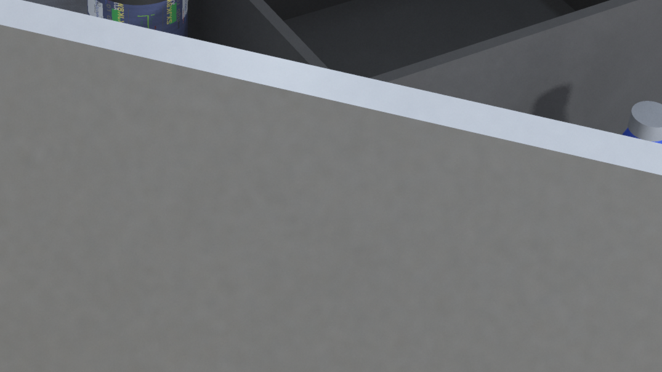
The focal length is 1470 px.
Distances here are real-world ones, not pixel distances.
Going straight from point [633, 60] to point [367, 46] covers 26.5 centimeters.
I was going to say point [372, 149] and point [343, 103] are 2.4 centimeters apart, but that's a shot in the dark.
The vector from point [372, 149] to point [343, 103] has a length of 2.5 centimeters.
